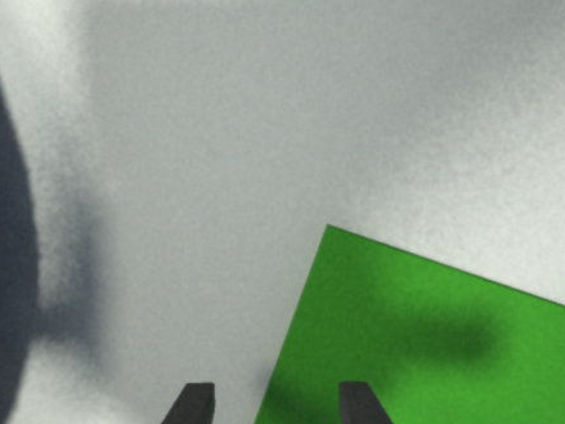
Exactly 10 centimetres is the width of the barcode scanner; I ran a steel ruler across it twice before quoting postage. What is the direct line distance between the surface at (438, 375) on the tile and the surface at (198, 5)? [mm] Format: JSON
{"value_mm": 107}
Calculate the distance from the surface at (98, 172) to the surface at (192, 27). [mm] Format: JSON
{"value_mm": 42}
